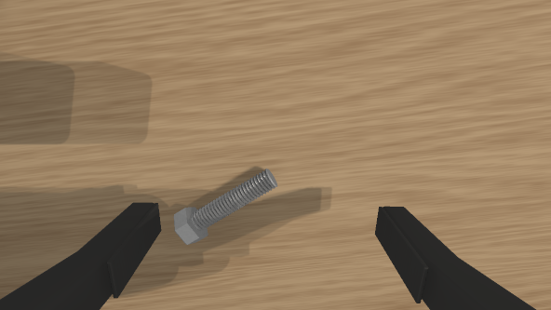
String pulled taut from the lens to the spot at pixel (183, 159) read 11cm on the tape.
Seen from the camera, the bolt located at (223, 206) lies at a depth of 10.6cm.
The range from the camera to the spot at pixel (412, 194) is 11.7cm.
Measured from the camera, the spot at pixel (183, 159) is 11cm away.
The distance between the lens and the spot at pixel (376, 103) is 10.6cm.
